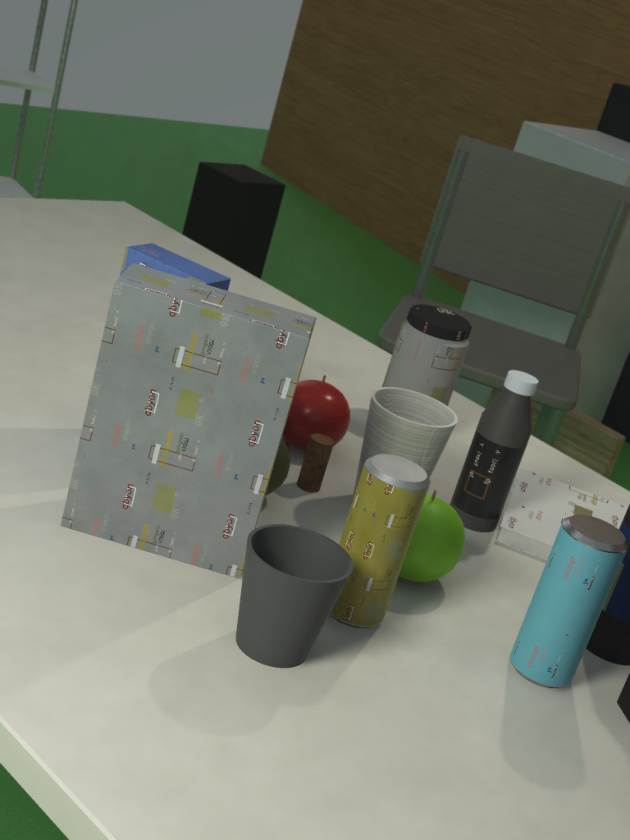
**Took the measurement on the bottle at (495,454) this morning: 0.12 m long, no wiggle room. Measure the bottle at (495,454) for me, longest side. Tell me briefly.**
From what you told me, 0.12 m.

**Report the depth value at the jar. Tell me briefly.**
The camera is 0.992 m from the jar.

